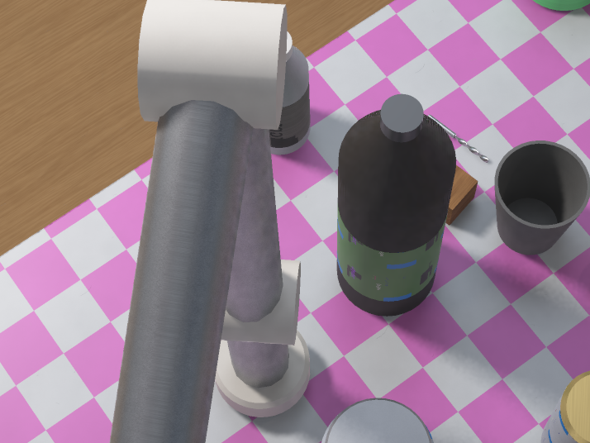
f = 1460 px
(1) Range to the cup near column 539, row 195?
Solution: About 1.314 metres.
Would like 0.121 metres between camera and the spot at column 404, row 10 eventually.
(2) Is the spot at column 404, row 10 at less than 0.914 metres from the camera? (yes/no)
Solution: No
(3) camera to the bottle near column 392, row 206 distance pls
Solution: The depth is 1.066 metres.
